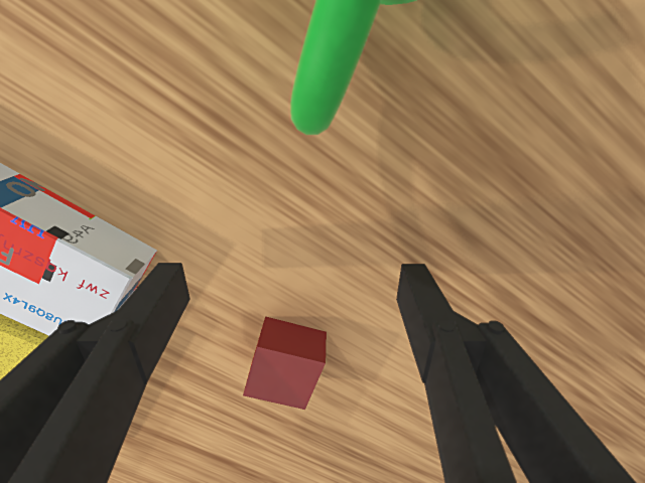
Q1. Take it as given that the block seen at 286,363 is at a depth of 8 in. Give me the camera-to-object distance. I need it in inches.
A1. 8

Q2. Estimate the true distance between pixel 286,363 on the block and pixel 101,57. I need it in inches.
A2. 7

